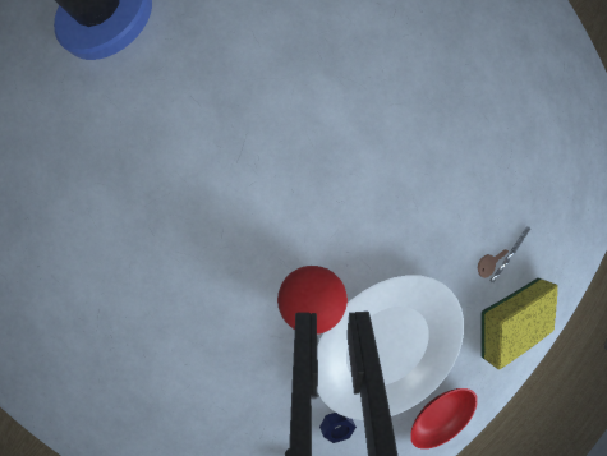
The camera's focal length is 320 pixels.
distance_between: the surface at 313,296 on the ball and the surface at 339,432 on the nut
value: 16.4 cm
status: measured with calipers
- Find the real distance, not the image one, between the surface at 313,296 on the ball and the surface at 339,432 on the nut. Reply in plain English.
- Straight-line distance, the surface at 313,296 on the ball to the surface at 339,432 on the nut: 16.4 cm.
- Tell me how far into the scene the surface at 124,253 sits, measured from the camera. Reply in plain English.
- The distance from the camera to the surface at 124,253 is 19.8 cm.
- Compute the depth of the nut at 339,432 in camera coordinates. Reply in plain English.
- Along the camera's viewing axis, the nut at 339,432 is 25.1 cm out.
